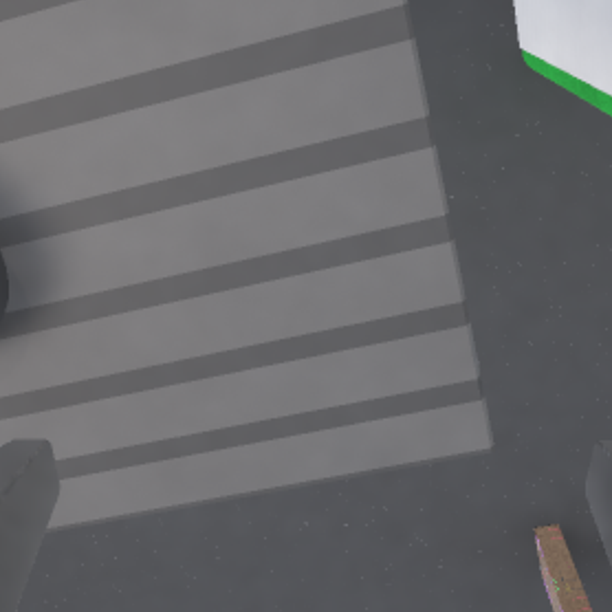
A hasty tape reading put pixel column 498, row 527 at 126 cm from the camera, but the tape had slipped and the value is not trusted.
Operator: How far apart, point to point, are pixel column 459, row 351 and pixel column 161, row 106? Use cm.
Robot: about 16.6 cm
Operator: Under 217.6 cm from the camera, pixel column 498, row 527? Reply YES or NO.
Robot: YES
